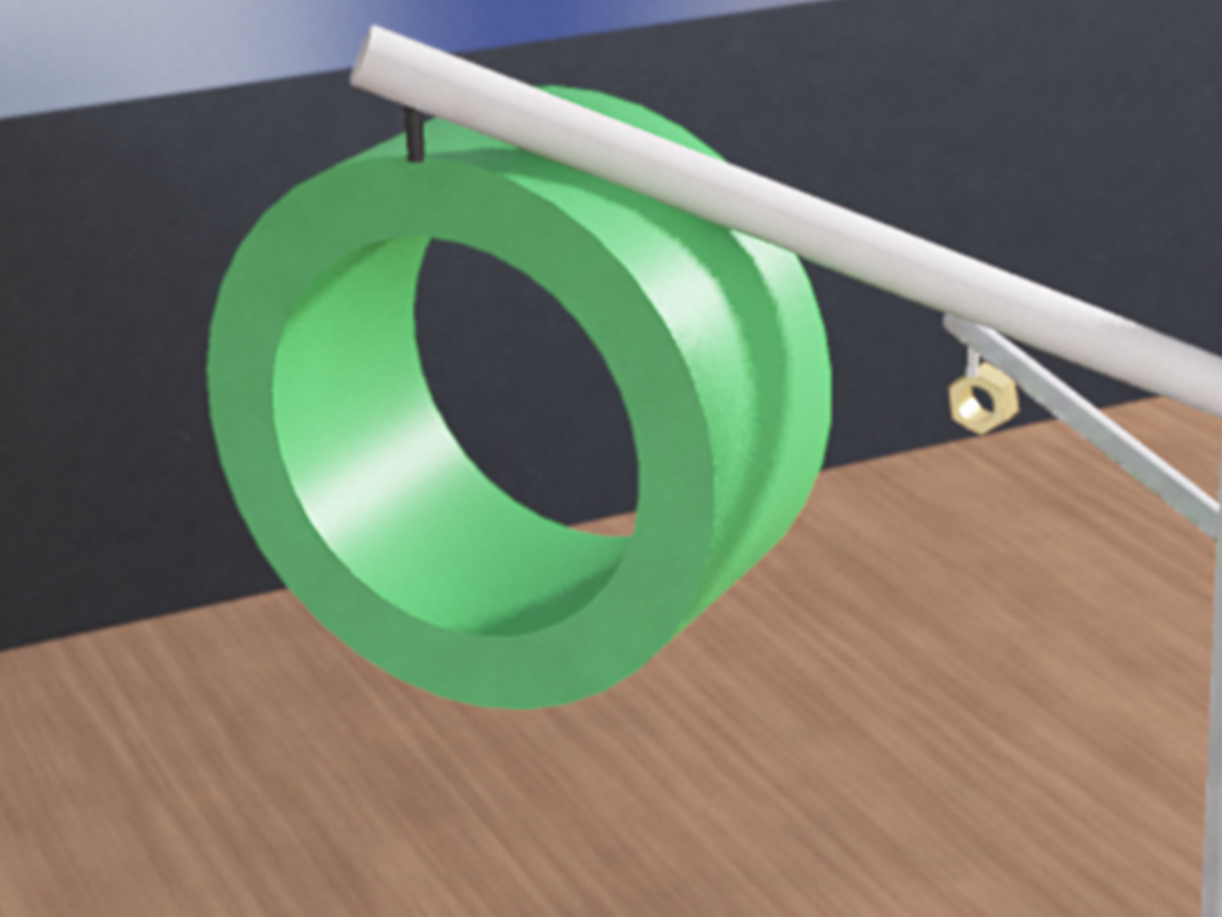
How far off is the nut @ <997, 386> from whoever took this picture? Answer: 60.2 centimetres.
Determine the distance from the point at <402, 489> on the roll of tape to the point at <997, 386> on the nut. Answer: 14.6 centimetres.
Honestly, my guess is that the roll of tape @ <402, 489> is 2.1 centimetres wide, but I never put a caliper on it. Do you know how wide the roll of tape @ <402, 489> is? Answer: 11.1 centimetres.
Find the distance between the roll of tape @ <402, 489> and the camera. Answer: 52.8 centimetres.
